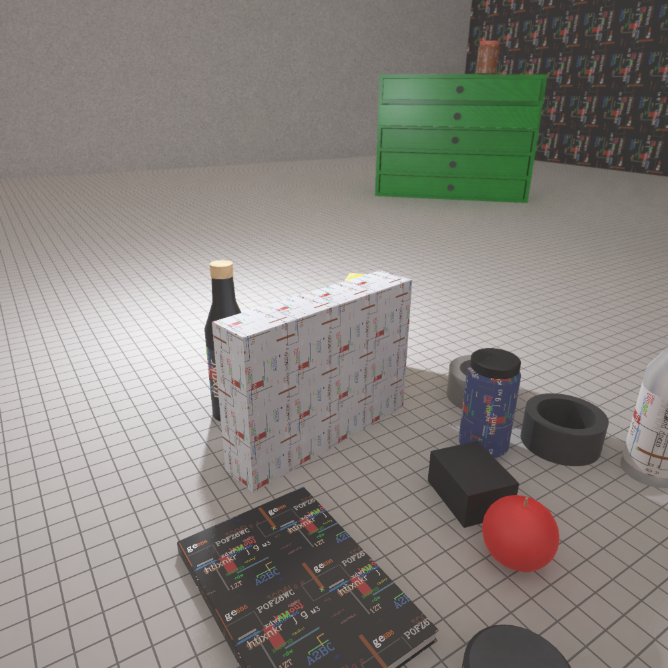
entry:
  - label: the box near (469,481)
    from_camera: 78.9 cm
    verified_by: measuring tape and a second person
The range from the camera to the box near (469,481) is 78.9 cm.
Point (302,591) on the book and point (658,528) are 53.4 cm apart.
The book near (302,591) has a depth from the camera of 66.3 cm.
